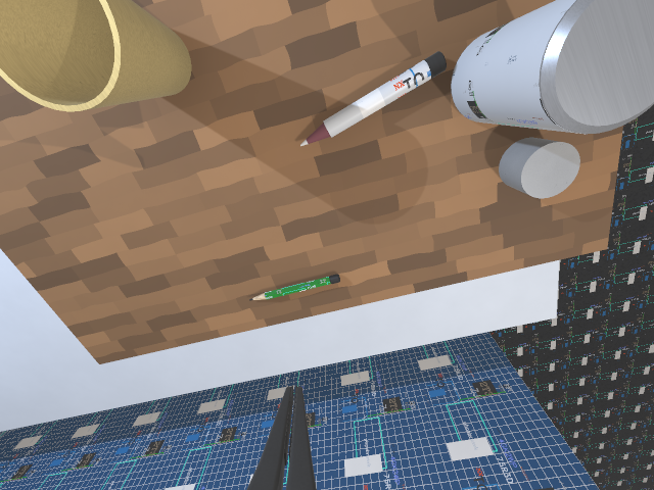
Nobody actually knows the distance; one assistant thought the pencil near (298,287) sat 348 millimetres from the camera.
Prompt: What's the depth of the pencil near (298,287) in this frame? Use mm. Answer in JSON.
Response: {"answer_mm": 322}

